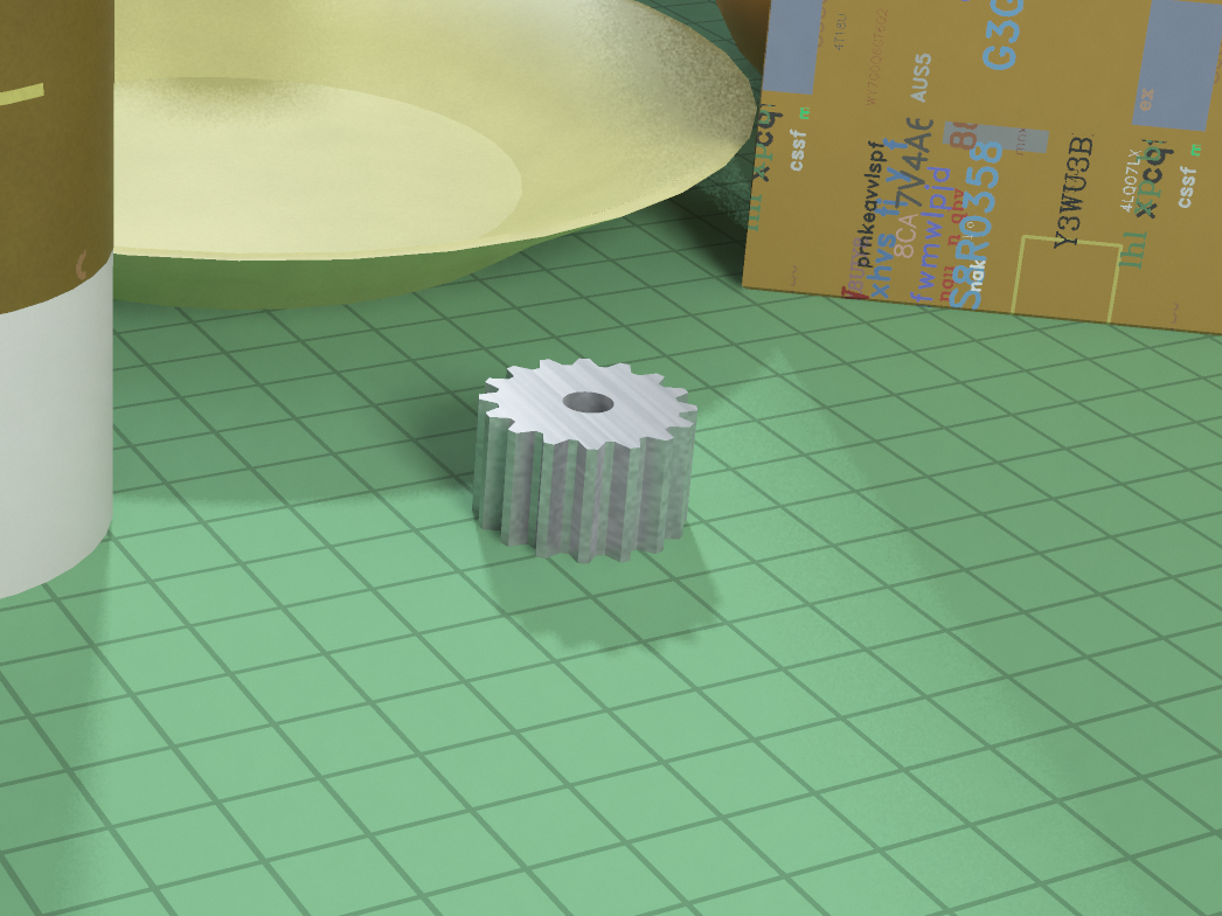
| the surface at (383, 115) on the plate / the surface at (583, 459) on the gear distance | 18 cm |
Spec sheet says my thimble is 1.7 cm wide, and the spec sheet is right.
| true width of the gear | 3 cm |
